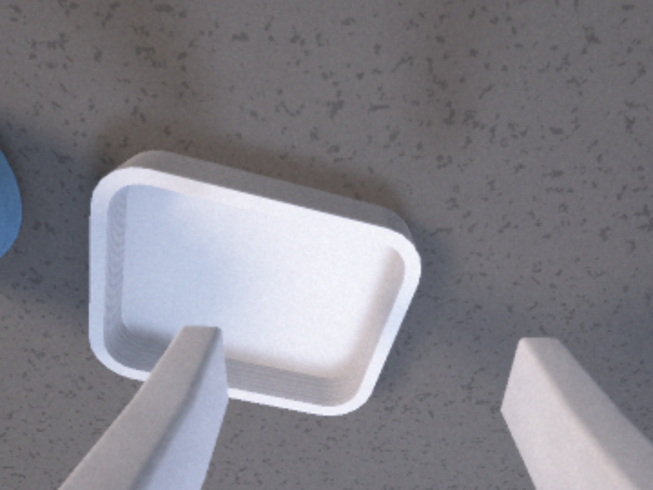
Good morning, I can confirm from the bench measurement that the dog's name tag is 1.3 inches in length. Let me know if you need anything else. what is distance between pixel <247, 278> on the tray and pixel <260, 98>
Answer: 2.8 inches
